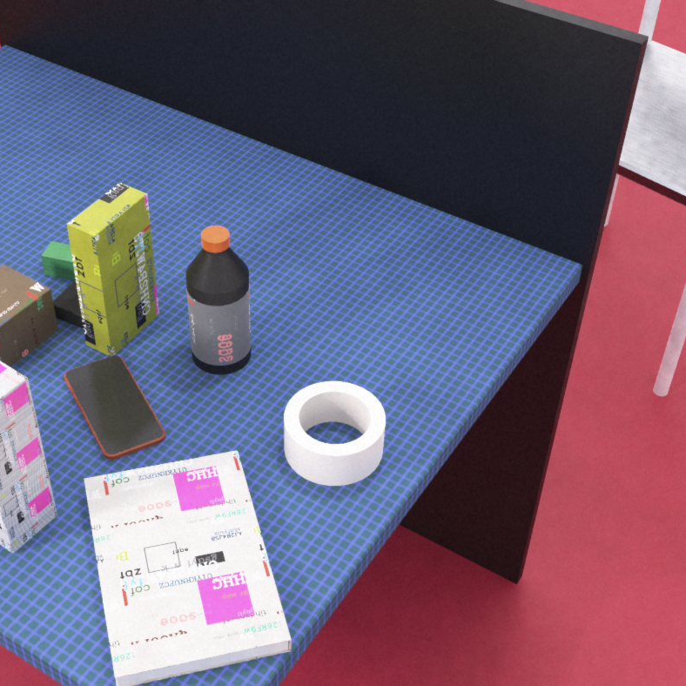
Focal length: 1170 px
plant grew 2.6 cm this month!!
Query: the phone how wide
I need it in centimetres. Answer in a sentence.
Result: The width across the phone works out to 6.9 cm.
